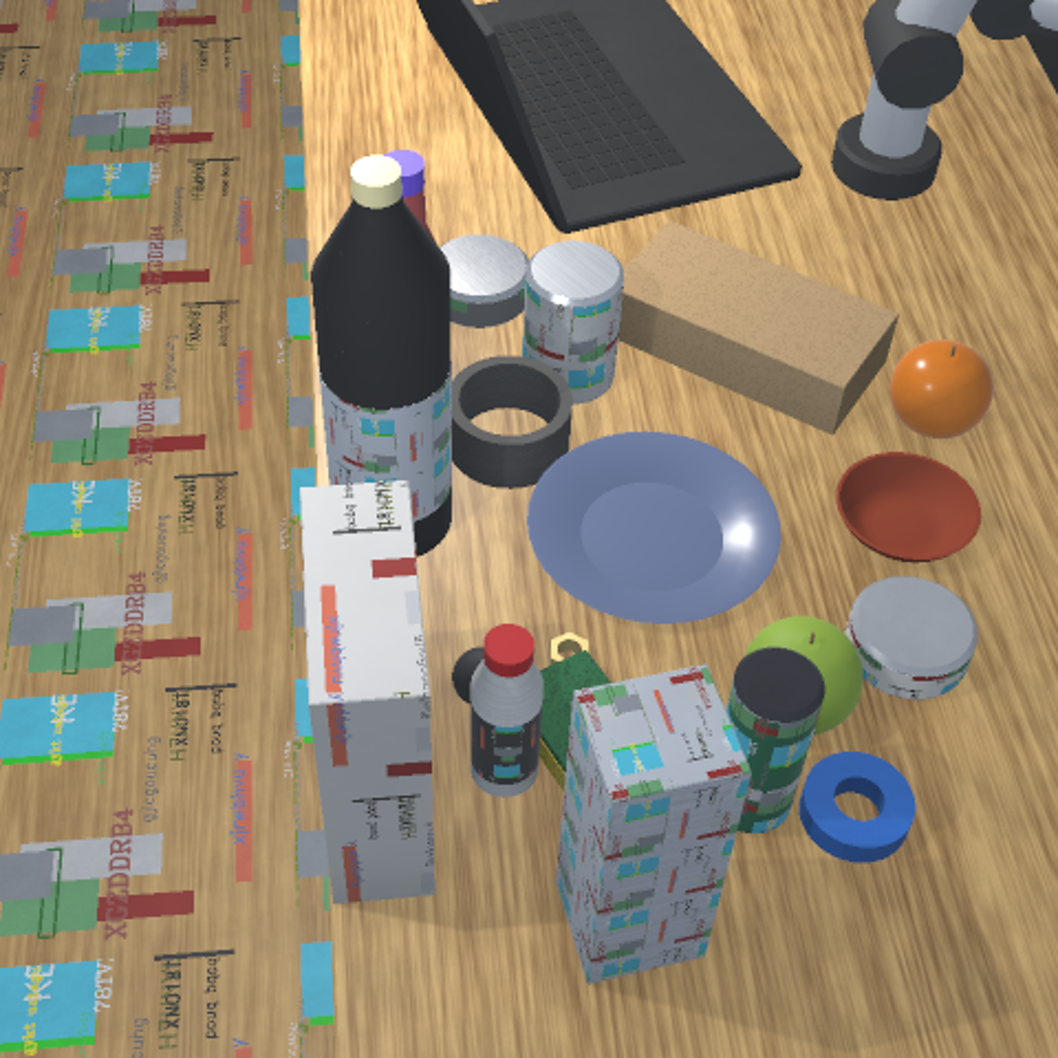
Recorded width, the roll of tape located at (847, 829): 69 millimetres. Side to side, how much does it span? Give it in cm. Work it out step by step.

Actual span ~ 6.9 cm (given)
No estimate is needed, so the answer is 6.9 cm.
